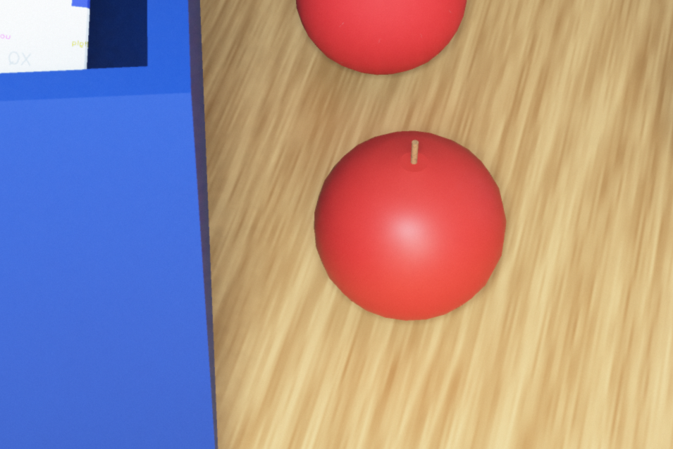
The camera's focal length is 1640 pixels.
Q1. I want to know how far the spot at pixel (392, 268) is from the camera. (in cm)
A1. 61.2 cm

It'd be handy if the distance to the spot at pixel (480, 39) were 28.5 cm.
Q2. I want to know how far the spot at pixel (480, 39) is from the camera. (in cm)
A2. 77.6 cm

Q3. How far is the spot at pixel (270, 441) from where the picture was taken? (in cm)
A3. 61.4 cm

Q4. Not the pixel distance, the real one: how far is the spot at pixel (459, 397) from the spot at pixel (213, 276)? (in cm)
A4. 11.5 cm

